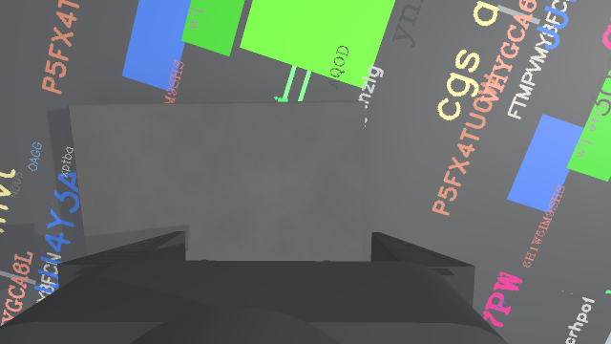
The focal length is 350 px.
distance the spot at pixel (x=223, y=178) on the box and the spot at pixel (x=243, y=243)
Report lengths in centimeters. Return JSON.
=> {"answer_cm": 4.7}
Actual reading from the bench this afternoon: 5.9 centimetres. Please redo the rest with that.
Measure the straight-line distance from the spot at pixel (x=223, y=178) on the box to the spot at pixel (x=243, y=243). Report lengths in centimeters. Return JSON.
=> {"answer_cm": 5.9}
